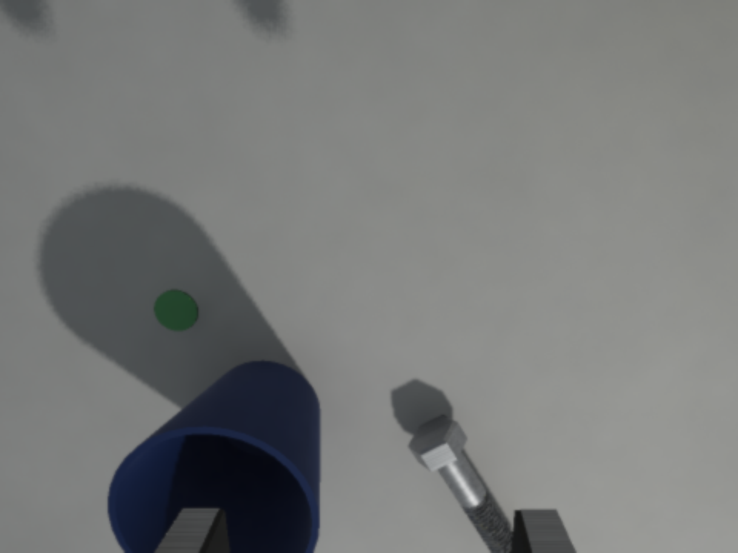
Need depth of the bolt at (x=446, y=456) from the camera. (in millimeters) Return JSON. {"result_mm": 264}
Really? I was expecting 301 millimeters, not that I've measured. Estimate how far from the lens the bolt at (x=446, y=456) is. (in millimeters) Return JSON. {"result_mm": 264}
